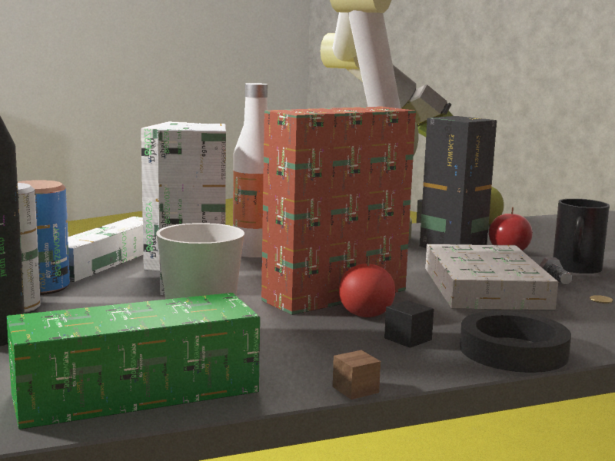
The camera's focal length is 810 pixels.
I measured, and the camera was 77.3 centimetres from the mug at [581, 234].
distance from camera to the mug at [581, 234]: 77.3 centimetres
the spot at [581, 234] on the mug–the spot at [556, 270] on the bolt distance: 4.3 centimetres
